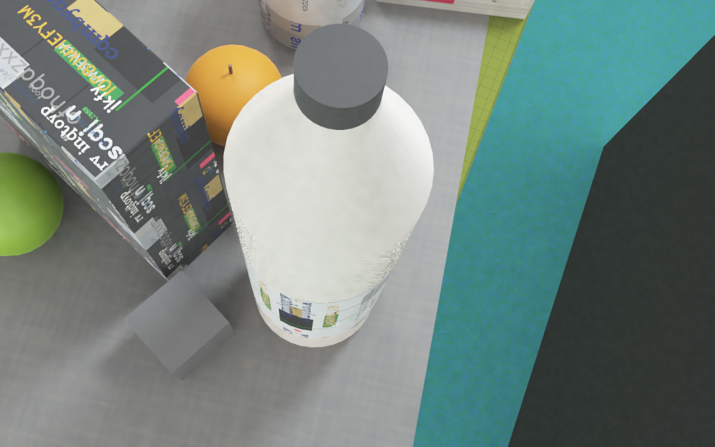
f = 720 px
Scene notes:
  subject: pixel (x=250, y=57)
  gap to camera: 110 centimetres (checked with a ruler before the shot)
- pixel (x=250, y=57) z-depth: 110 centimetres.
